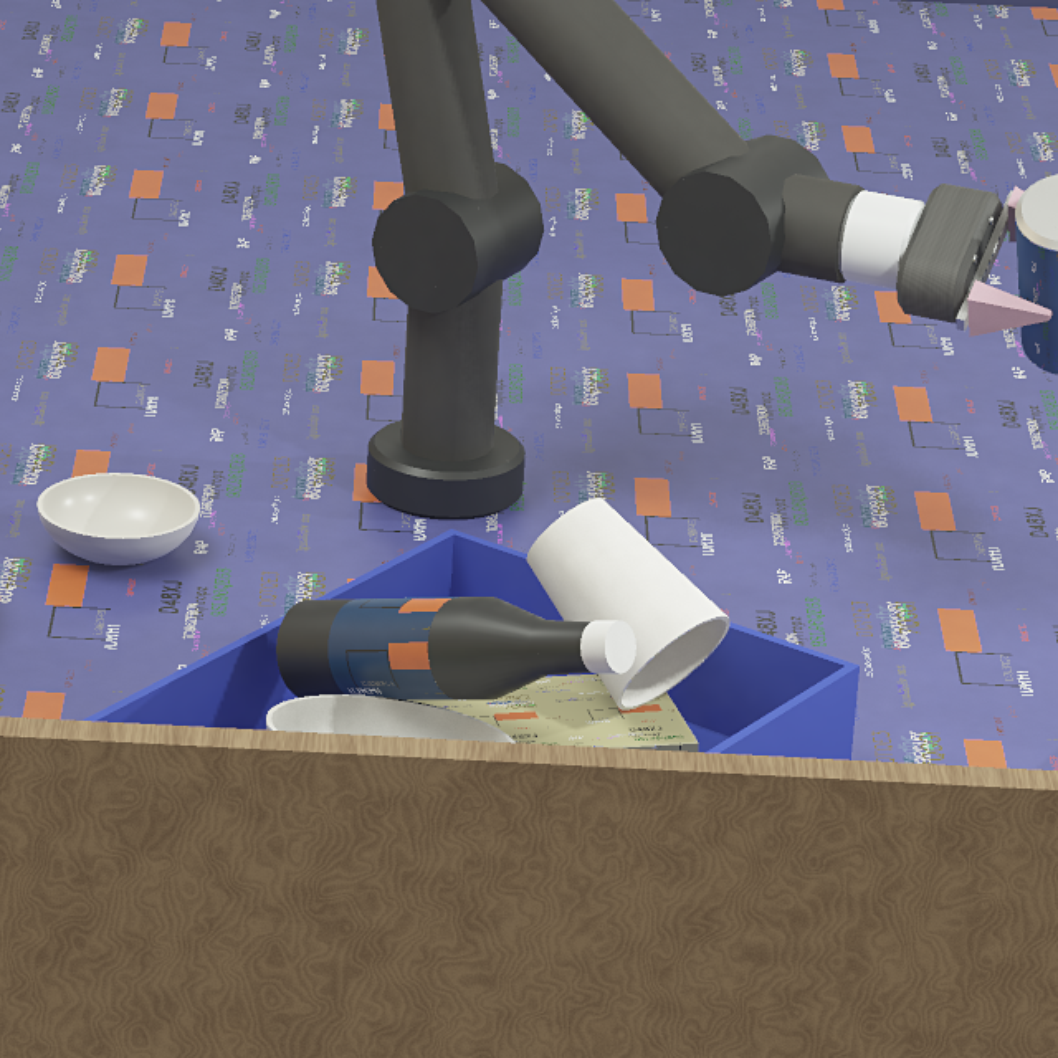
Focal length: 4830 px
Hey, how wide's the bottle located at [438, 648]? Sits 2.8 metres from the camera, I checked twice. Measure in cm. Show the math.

Distance from the camera = 280.0 cm (from the question)
Endpoints: (456, 597), (456, 700)
Size in pixels = 700 - 597 = 103 px
Physical size = distance from the camera * size in pixels / focal length = 280.0 * 103 / 4830 = 6.0 cm
